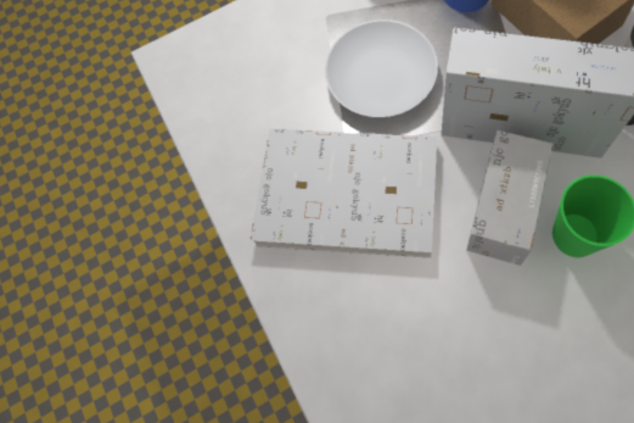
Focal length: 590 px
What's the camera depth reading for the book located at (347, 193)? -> 75.6 cm
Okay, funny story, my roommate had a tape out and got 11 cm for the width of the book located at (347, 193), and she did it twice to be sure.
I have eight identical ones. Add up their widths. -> 88 cm
